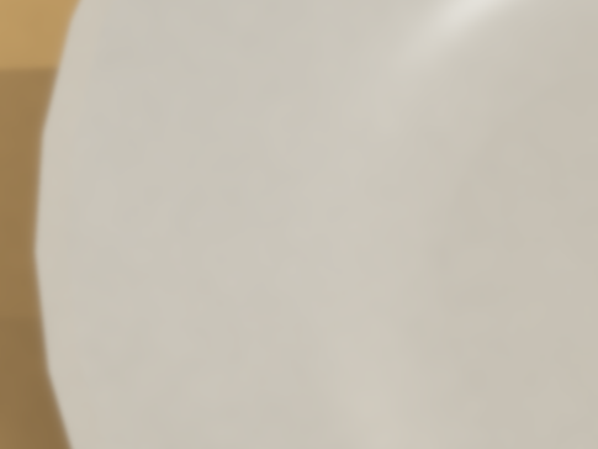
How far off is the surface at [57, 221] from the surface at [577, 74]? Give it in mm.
The Euclidean distance from the surface at [577, 74] to the surface at [57, 221] measures 71 millimetres.
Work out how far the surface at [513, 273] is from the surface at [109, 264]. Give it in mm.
The direct distance between the surface at [513, 273] and the surface at [109, 264] works out to 51 millimetres.
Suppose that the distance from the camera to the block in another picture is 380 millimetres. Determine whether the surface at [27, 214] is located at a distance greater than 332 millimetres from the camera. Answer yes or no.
No
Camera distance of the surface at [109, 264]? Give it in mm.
The depth of the surface at [109, 264] is 209 millimetres.
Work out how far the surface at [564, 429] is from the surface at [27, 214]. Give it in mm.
Measured in 3D, the distance from the surface at [564, 429] to the surface at [27, 214] is 66 millimetres.
